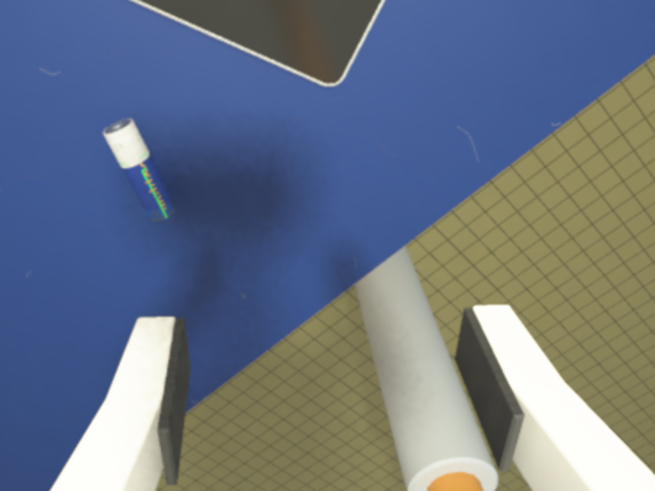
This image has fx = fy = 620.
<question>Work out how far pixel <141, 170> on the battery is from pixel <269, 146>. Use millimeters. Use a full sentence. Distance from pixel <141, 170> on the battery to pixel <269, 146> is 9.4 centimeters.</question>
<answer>Between pixel <141, 170> on the battery and pixel <269, 146>, the distance is 94 millimeters.</answer>
